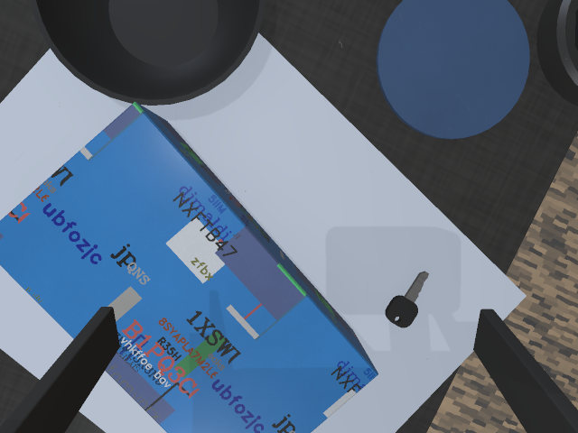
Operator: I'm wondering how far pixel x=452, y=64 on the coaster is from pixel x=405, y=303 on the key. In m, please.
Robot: Roughly 0.15 meters.
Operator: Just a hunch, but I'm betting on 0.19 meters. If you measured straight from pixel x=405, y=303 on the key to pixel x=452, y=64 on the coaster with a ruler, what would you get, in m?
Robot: Around 0.15 meters, point to point.
